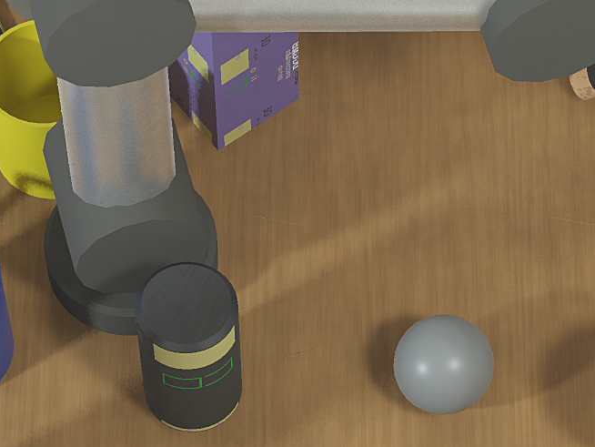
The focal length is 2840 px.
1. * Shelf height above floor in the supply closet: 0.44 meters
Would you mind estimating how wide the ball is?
0.07 meters
